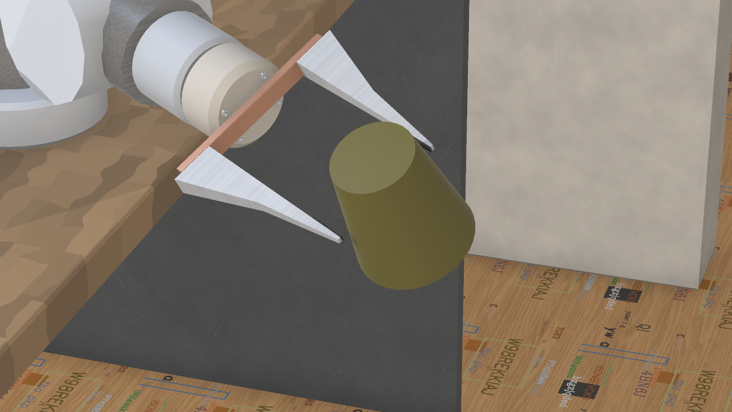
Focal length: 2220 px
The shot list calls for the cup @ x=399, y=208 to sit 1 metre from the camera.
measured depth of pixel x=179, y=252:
2.37 metres.
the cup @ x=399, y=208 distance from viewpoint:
1.24 metres.
